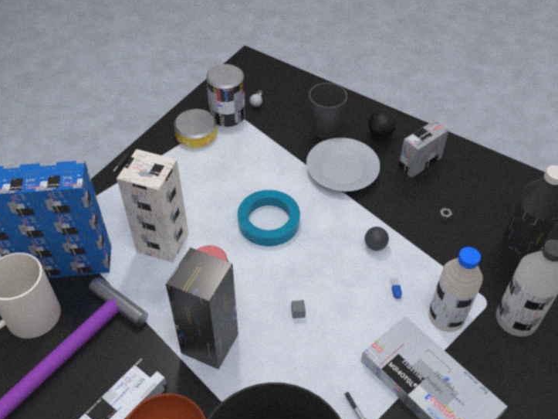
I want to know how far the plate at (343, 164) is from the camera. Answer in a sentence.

It's roughly 1.302 m from the lens.

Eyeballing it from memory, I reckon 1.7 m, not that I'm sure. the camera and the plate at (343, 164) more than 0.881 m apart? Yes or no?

yes

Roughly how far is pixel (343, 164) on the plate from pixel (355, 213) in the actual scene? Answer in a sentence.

I'd say 0.123 m.

